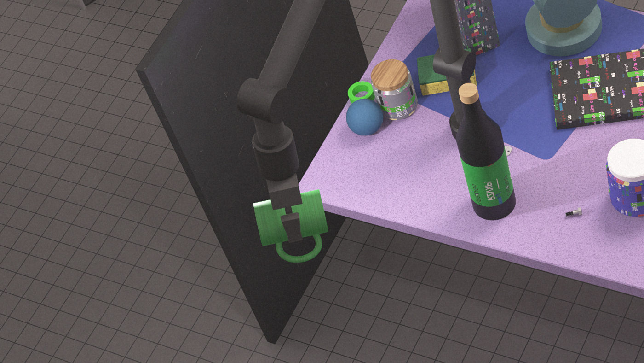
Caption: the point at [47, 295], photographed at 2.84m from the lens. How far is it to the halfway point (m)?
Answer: 1.42m
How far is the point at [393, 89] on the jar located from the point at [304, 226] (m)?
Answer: 0.44m
